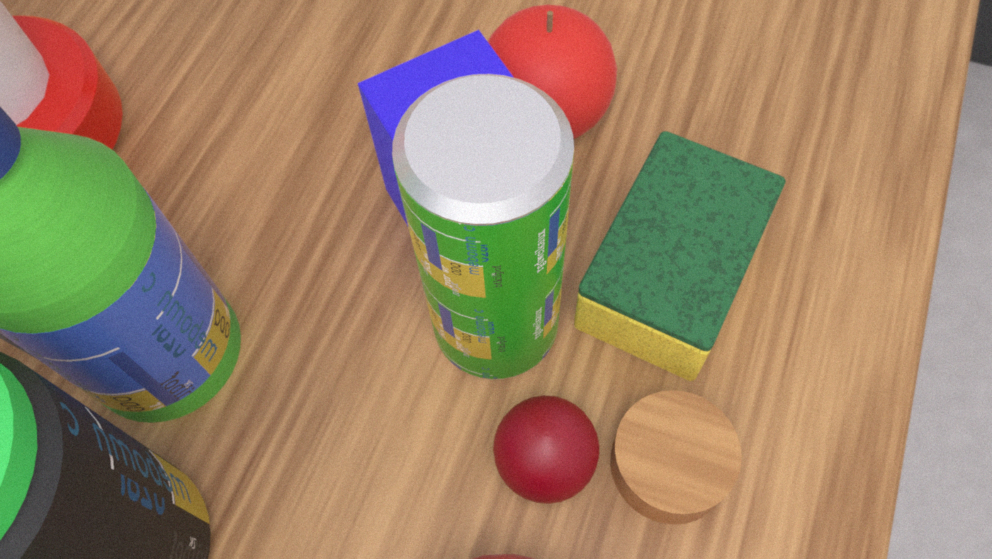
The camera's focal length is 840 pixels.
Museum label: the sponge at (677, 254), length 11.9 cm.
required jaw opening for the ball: 5 cm
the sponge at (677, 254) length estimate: 11.9 cm
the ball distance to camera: 38.3 cm
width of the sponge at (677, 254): 7.1 cm
